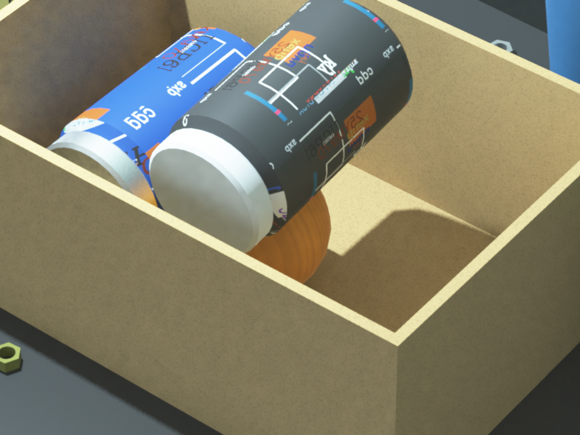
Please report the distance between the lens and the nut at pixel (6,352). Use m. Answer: 1.34 m.
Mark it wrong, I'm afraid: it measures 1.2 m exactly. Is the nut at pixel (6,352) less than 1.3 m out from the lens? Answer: Yes.
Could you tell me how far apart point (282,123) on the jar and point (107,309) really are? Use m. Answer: 0.12 m.
